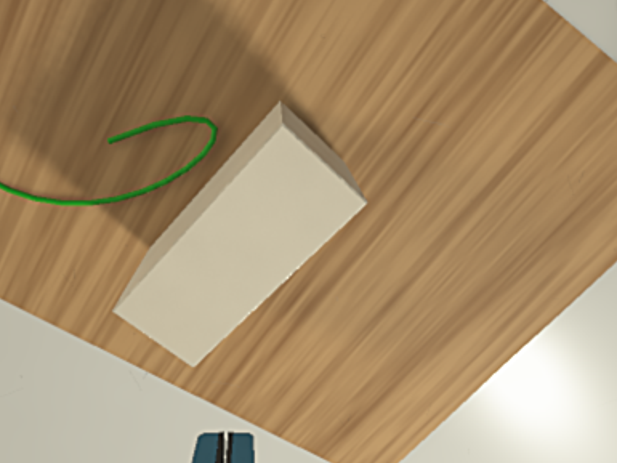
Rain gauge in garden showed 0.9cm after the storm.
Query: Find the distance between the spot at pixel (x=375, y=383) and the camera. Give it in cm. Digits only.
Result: 32.6
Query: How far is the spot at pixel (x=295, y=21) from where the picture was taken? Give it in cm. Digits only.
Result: 23.1
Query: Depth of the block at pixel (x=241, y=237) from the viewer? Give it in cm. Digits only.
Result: 19.7
